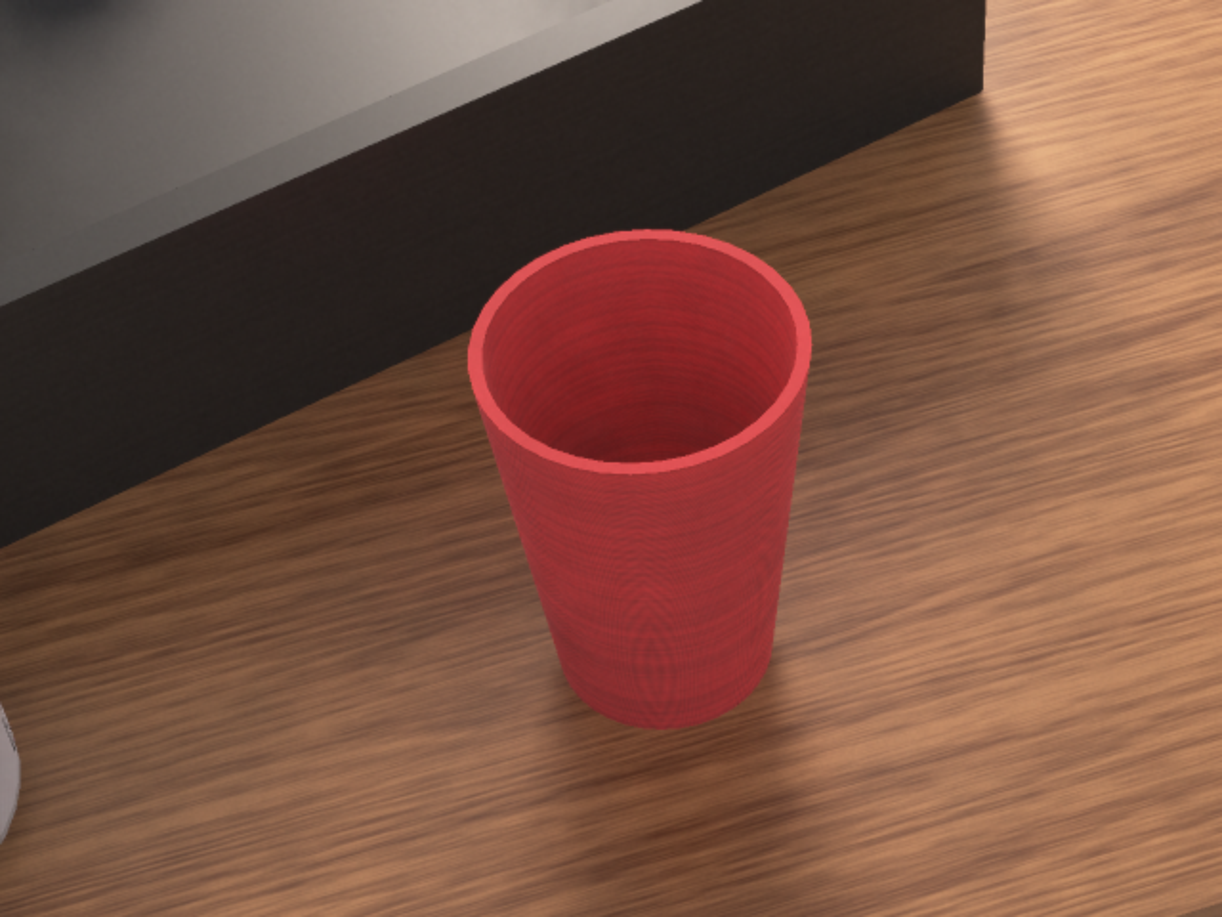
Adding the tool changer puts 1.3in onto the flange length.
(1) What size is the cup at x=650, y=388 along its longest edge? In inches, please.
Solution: roughly 4.5in
